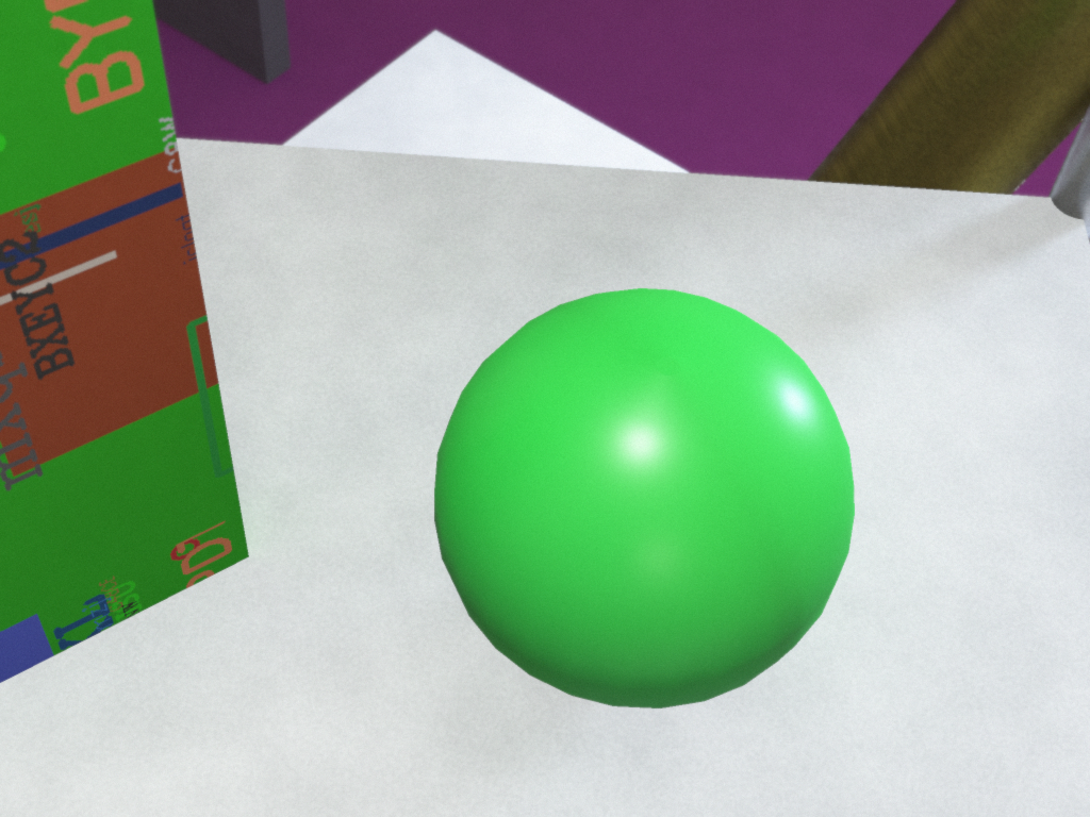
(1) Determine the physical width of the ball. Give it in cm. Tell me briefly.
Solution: 6.9 centimeters, roughly.
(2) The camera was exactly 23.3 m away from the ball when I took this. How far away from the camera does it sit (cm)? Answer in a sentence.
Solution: About 23.3 centimeters, going by the photo. Is 23.3 m a typo?
